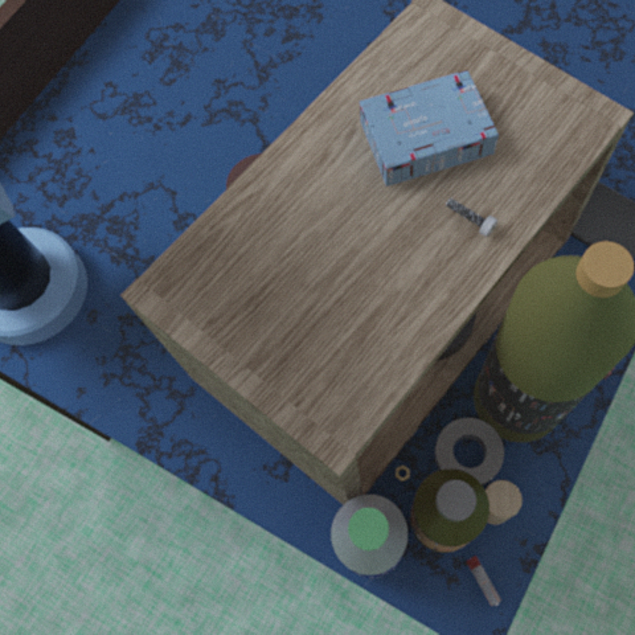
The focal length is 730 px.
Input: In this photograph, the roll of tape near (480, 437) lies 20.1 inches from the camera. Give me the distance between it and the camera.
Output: 20.1 inches
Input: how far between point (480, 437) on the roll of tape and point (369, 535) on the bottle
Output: ~5.6 inches
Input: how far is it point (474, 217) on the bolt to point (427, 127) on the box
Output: ~2.3 inches
